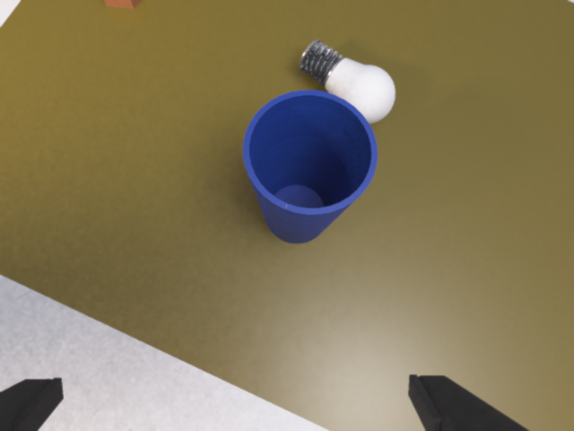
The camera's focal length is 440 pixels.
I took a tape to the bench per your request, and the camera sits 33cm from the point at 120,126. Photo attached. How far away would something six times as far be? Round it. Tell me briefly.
Going by the figure you gave, it's 198cm.
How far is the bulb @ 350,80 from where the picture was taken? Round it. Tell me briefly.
The camera is 31cm from the bulb @ 350,80.
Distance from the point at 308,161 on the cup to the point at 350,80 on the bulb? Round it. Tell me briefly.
Straight line: 7cm.
